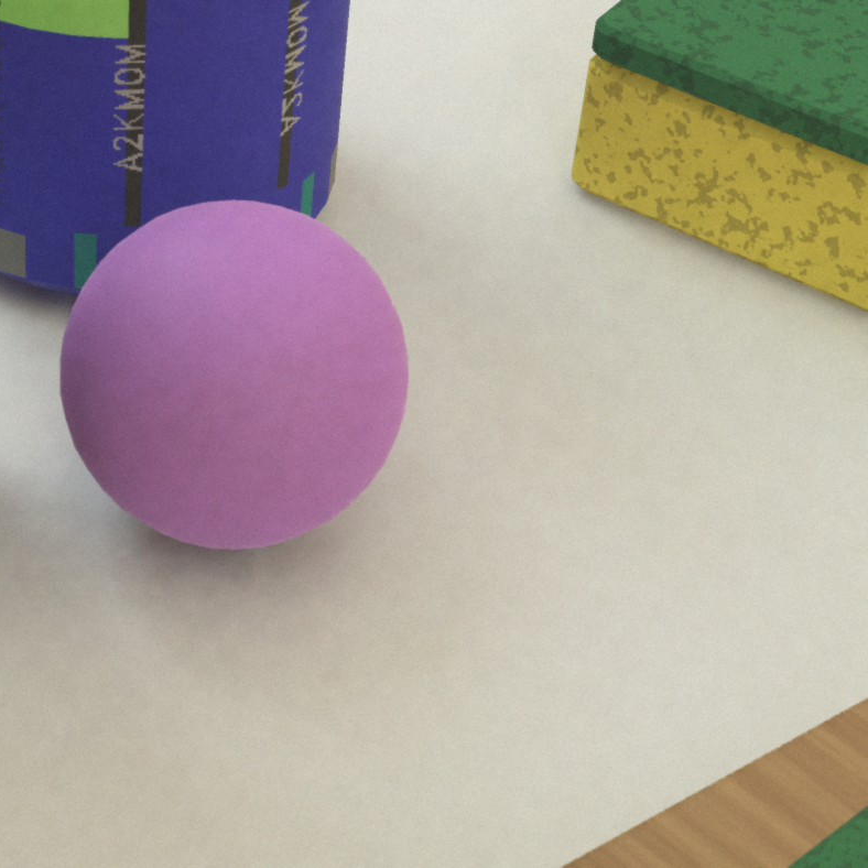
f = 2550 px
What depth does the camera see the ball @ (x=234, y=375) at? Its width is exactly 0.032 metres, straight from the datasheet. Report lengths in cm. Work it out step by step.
Actual span = 3.2 cm (from the question)
Endpoints: (60, 375), (408, 375)
Span in the image = 408 - 60 = 348 px
Distance = focal length × actual span / span in the image = 2550 × 3.2 / 348 = 23.4 cm
